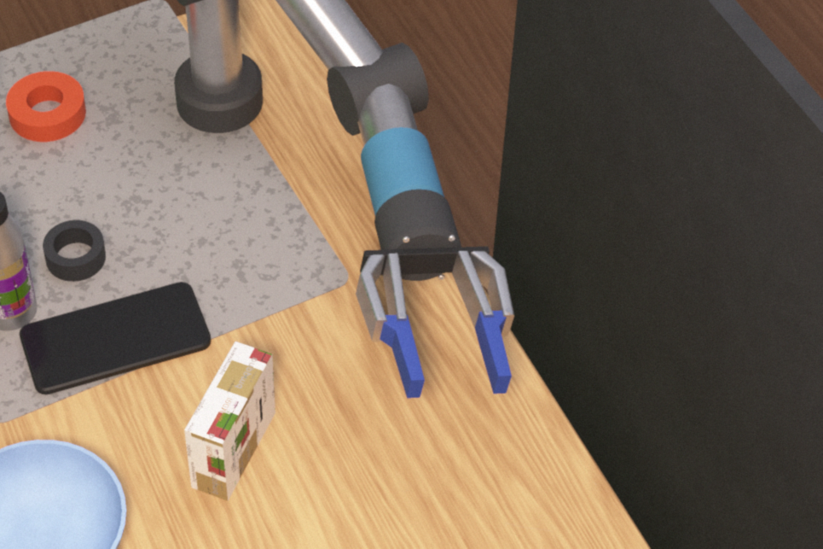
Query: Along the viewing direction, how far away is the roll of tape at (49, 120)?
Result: 1.54 m
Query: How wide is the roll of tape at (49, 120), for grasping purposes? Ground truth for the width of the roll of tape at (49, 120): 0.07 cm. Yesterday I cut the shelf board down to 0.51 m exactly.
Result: About 0.07 m, going by the photo. Is 0.07 cm a typo?
